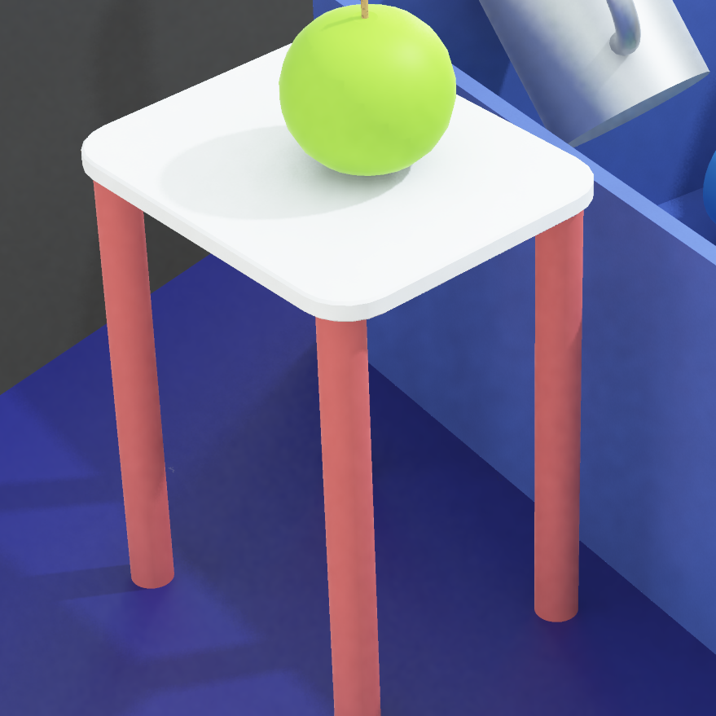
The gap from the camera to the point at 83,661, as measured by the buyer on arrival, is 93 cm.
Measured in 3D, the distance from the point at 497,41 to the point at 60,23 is 25.2 cm.
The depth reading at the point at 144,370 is 91.2 cm.
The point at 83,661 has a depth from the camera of 93 cm.
